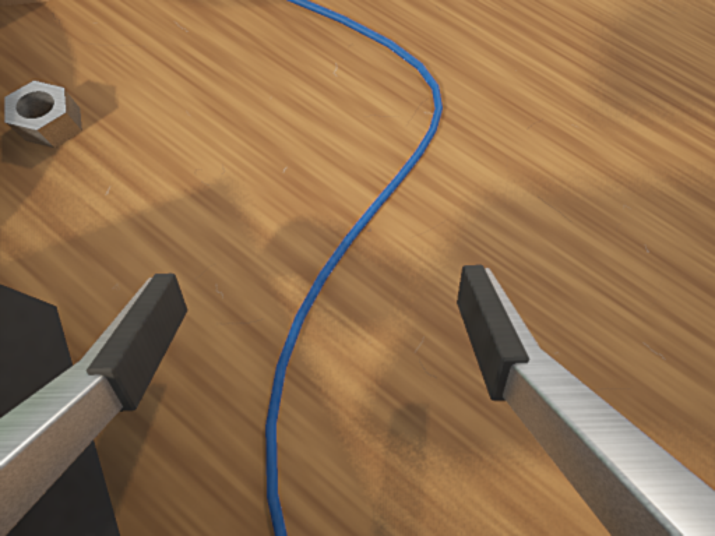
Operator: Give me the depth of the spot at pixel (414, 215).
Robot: The depth is 0.14 meters.
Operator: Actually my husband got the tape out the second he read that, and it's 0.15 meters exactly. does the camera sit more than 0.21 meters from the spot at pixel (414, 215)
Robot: No.
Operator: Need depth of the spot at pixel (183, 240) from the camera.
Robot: Depth: 0.14 meters.
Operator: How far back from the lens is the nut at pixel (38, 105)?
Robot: 0.15 meters from the camera.
